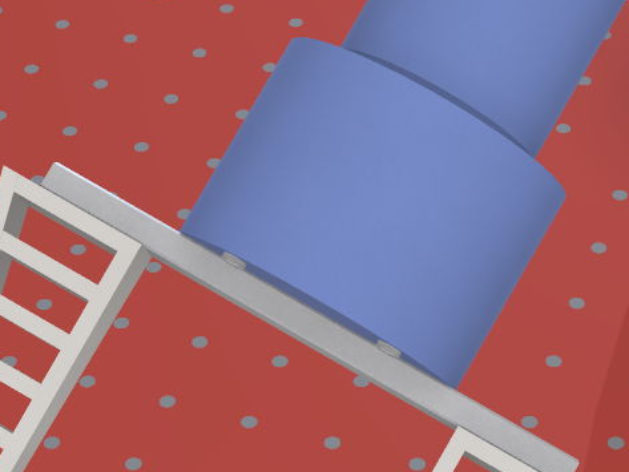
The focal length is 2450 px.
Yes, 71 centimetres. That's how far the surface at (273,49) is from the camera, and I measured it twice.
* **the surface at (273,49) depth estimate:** 71 centimetres
